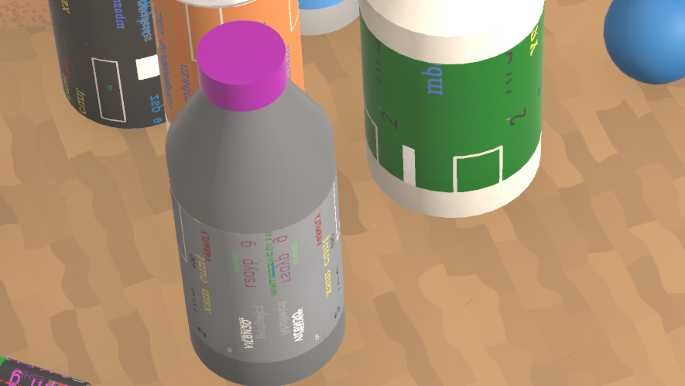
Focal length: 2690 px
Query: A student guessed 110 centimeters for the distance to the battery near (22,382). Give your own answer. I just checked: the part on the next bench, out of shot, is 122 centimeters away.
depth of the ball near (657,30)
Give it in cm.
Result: Approximately 105.3 centimeters.
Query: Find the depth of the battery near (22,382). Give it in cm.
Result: Approximately 98.2 centimeters.
